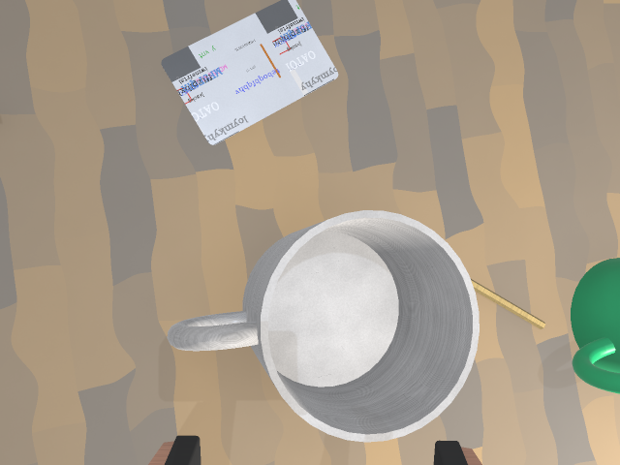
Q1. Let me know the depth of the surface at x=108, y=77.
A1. 279 mm

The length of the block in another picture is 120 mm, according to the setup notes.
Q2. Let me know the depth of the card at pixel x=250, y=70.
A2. 294 mm

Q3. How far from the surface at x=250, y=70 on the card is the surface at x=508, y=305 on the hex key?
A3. 203 mm

